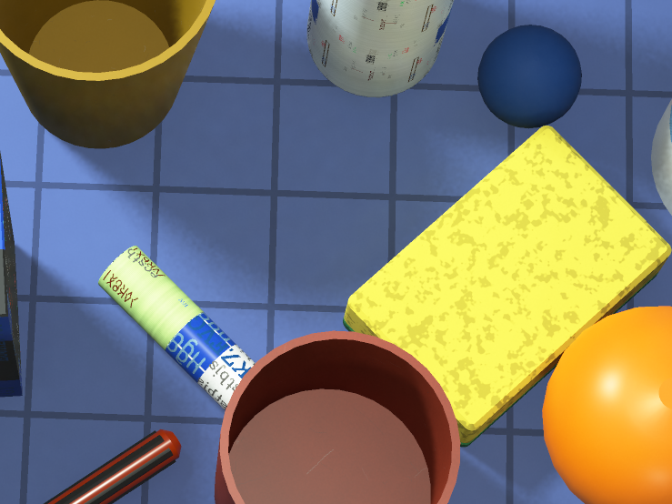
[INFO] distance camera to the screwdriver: 104.6 cm
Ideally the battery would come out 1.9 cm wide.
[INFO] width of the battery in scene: 2.1 cm
